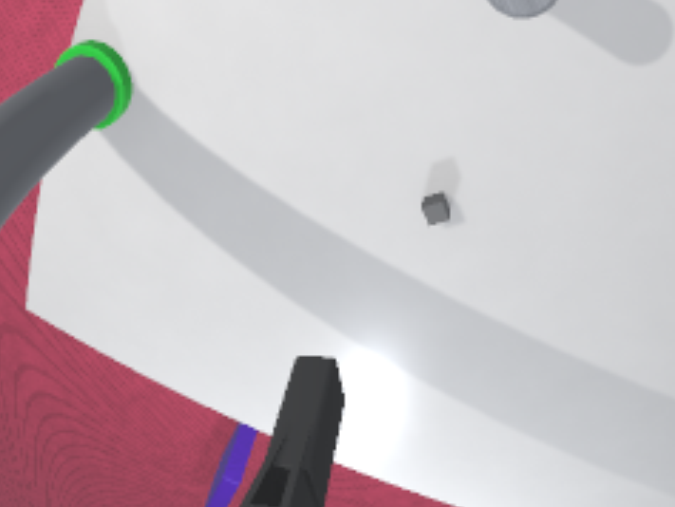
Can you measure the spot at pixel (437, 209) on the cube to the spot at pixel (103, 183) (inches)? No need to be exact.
Approx. 15 inches.
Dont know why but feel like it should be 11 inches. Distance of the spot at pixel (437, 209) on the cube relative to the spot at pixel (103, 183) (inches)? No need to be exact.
Approx. 15 inches.
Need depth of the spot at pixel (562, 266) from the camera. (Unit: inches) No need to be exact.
Approx. 24 inches.
